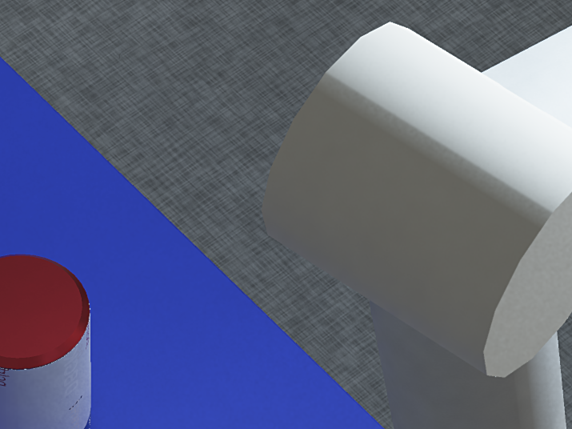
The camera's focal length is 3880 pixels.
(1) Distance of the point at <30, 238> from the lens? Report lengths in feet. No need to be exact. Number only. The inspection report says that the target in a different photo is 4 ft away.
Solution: 7
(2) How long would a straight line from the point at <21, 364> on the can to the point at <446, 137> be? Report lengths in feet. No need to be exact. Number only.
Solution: 2
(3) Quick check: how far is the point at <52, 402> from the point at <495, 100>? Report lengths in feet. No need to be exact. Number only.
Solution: 2
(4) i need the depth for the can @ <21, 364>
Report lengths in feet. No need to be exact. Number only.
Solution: 7
